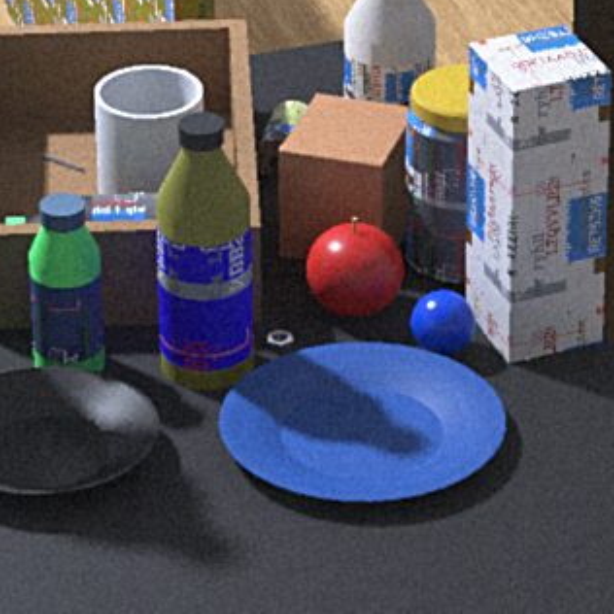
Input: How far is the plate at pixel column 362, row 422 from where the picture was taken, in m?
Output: 2.56 meters from the camera.
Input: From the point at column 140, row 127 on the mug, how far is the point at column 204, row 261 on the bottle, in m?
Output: Looks like 0.21 meters.
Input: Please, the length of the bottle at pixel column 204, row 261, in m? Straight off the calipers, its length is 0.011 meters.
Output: 0.011 meters can't be right. It looks like about 0.19 meters.
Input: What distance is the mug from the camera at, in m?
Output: Its depth is about 2.74 meters.
